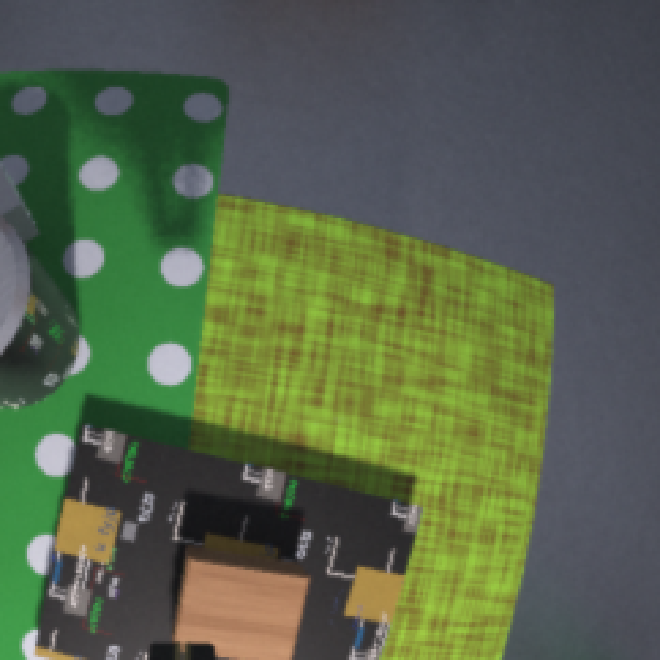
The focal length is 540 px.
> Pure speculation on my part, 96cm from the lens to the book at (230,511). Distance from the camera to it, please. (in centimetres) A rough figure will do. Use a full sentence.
Along the camera's viewing axis, the book at (230,511) is 26cm out.
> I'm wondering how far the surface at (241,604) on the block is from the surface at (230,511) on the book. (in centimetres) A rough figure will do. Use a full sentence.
Between the surface at (230,511) on the book and the surface at (241,604) on the block, the distance is 5cm.
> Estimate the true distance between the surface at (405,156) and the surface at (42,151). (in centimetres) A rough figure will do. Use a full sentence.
A straight line from the surface at (405,156) to the surface at (42,151) would be 129cm long.
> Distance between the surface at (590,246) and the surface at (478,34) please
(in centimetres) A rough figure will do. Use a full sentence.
Measured point to point, the surface at (590,246) and the surface at (478,34) are 79cm apart.
